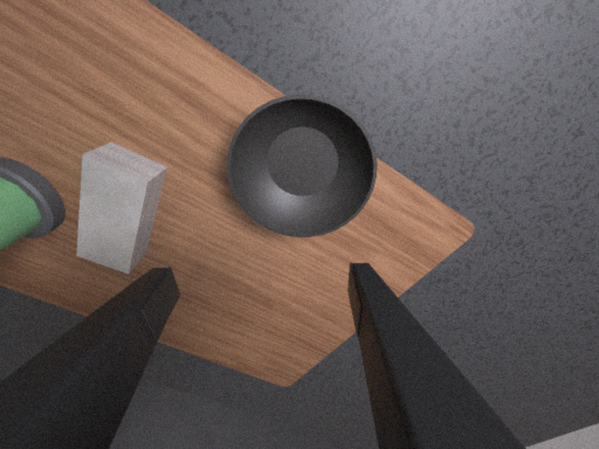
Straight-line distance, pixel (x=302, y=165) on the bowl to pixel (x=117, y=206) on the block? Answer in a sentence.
The 3D distance between pixel (x=302, y=165) on the bowl and pixel (x=117, y=206) on the block comes to 180 millimetres.
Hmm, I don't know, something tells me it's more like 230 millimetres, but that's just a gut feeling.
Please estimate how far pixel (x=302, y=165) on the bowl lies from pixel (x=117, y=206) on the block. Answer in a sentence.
The Euclidean distance from pixel (x=302, y=165) on the bowl to pixel (x=117, y=206) on the block measures 180 millimetres.
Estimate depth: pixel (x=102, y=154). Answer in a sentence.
The depth of pixel (x=102, y=154) is 237 millimetres.
